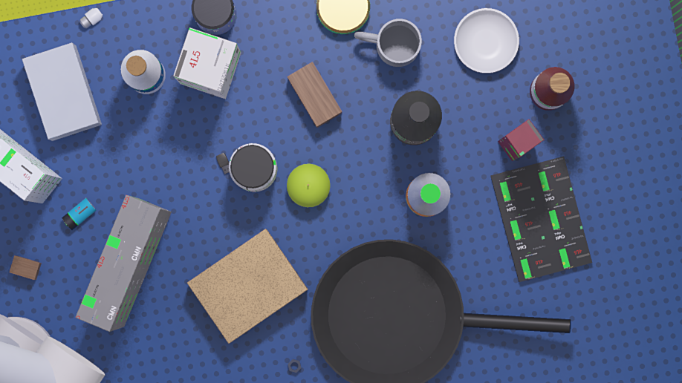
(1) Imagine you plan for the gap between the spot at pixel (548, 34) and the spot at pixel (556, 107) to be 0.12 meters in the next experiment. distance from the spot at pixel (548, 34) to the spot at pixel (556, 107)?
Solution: 0.13 meters
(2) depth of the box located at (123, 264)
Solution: 4.15 meters
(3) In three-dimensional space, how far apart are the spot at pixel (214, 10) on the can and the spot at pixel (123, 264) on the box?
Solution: 0.44 meters
